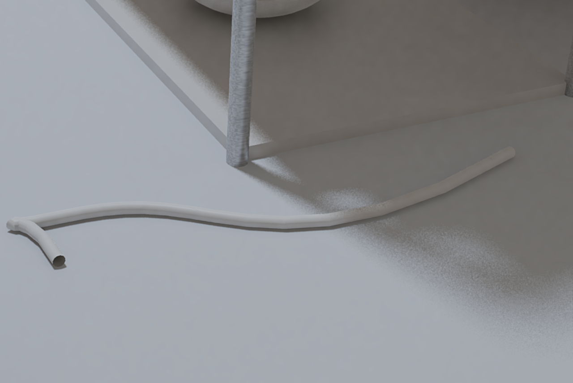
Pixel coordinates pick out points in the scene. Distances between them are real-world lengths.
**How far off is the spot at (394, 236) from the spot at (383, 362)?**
Around 10.1cm

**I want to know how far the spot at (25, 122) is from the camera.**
Around 73.6cm

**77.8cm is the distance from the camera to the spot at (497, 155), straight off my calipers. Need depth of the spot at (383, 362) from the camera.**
Around 61.6cm

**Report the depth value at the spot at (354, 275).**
Around 67.5cm

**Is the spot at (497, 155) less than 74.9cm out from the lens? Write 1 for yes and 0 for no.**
0

